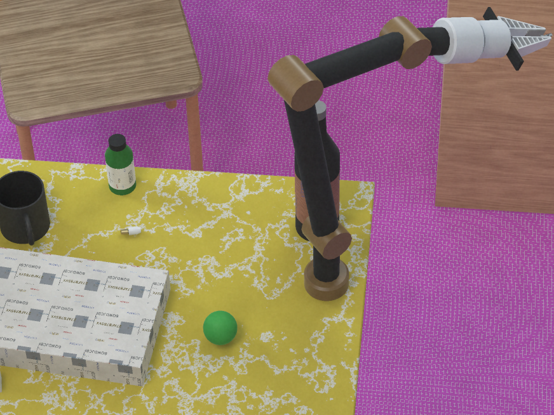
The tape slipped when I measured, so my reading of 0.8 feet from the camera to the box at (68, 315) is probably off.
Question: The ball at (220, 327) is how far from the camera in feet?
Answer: 10.1 feet from the camera.

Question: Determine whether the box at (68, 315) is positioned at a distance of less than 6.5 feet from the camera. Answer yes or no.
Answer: No

